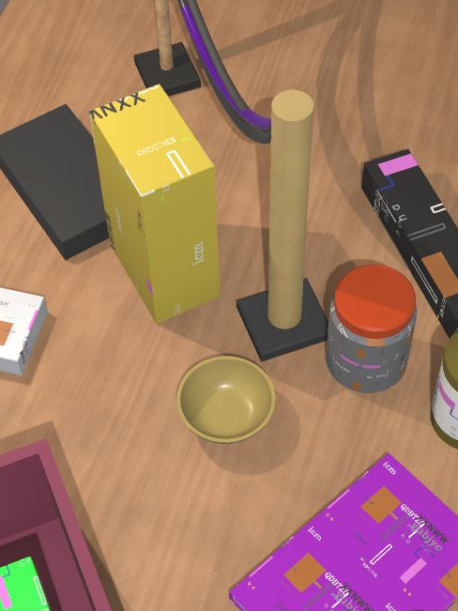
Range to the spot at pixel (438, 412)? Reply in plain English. The spot at pixel (438, 412) is at a depth of 105 centimetres.
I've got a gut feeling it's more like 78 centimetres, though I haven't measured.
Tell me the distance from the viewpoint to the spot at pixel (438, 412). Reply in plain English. The spot at pixel (438, 412) has a depth from the camera of 105 centimetres.
